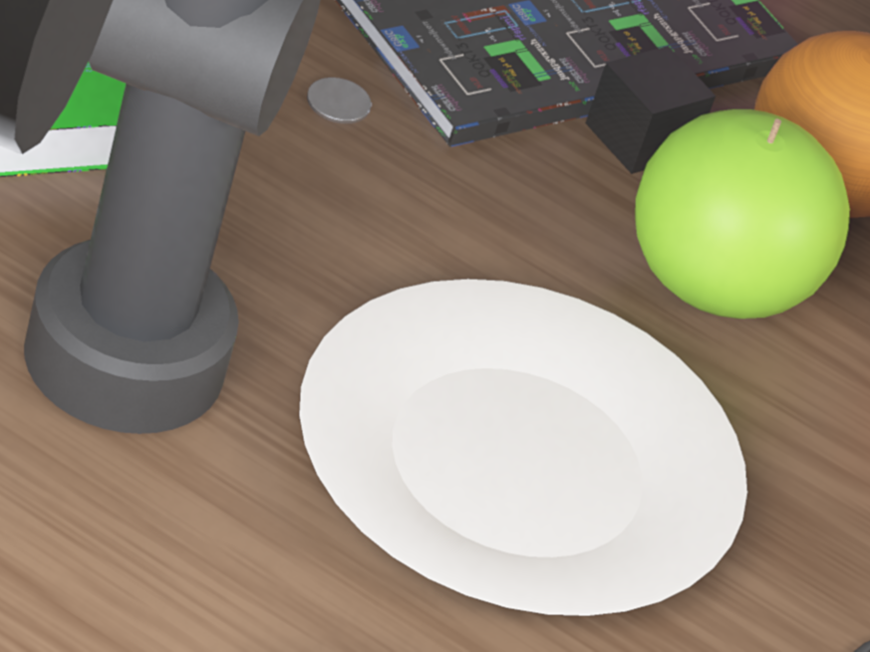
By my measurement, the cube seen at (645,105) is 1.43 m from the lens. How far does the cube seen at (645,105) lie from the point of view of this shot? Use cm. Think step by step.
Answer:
Distance from the camera = 143.0 cm (from the question)
There's nothing to calculate: the depth is 143.0 cm.
